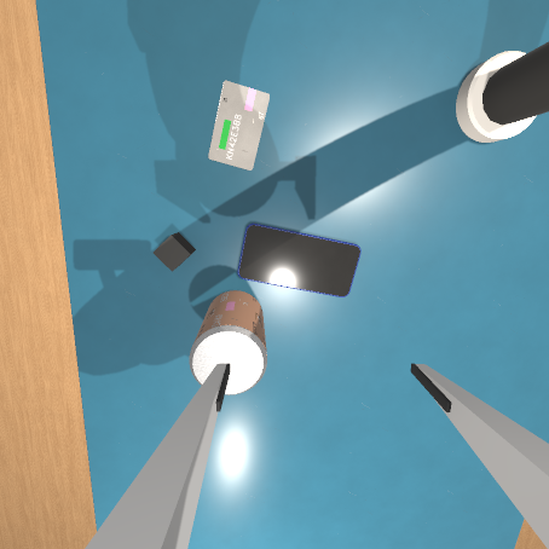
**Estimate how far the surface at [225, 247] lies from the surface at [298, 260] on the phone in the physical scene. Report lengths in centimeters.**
9.4

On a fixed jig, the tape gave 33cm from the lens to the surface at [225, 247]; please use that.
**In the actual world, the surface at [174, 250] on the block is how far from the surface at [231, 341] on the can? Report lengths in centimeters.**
12.8

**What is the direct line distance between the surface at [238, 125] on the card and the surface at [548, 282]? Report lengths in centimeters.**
47.3

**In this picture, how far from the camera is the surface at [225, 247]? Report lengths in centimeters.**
33

